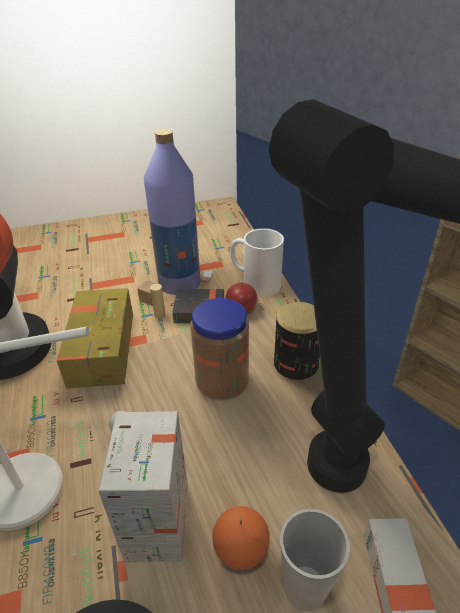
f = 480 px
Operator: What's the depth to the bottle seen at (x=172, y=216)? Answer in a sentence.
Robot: Along the camera's viewing axis, the bottle seen at (x=172, y=216) is 84.6 cm out.
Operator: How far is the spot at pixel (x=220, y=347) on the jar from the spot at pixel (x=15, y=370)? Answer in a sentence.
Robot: From the spot at pixel (x=220, y=347) on the jar to the spot at pixel (x=15, y=370) it is 35.9 cm.
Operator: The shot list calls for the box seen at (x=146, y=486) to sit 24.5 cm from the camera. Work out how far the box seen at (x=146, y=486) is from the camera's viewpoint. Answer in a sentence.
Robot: The distance from the camera to the box seen at (x=146, y=486) is 46.1 cm.
